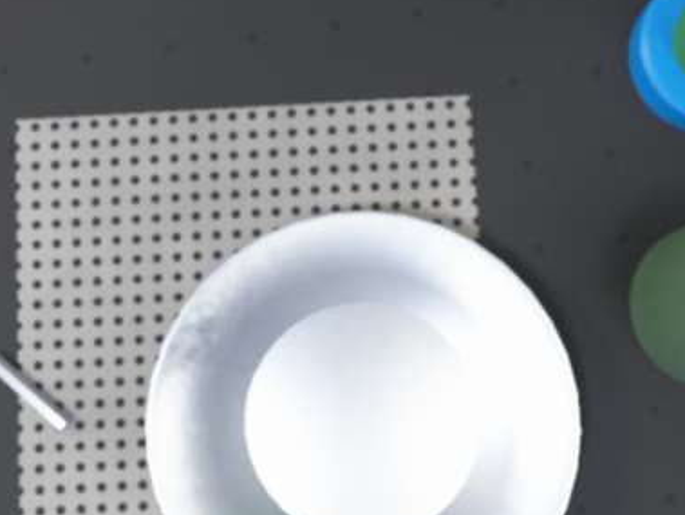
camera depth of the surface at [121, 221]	39.9 cm
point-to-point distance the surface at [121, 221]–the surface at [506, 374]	22.9 cm
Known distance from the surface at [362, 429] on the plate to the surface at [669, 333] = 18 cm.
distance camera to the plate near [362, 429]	41.2 cm
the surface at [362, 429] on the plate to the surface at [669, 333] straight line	18 cm
